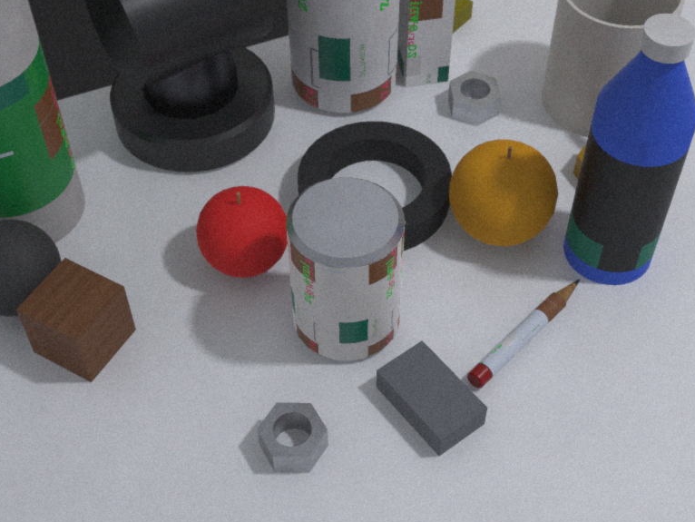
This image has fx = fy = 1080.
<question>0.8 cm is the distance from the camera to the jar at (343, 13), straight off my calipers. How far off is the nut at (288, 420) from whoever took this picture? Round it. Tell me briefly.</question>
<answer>Its depth is about 0.7m.</answer>
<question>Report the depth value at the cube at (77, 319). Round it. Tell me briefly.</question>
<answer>Depth: 0.7m.</answer>
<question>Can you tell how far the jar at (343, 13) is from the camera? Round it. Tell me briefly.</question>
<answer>About 0.8m, going by the photo. Is 0.8 cm a typo?</answer>
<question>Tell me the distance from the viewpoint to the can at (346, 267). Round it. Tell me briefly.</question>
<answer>Looks like 0.65m.</answer>
